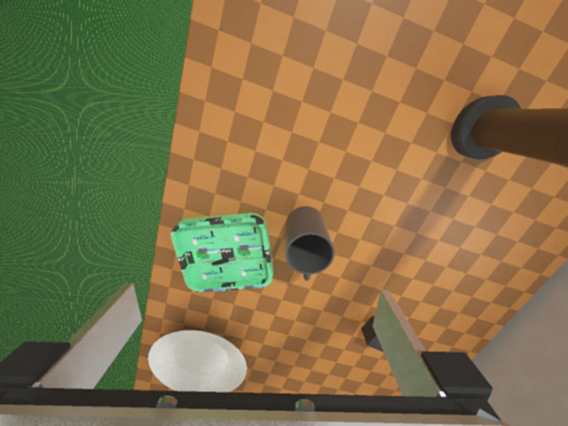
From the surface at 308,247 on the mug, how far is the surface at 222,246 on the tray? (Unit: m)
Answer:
Roughly 0.162 m in a straight line.
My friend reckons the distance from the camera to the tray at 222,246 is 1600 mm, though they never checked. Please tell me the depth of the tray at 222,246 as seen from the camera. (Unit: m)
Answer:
0.451 m, roughly.
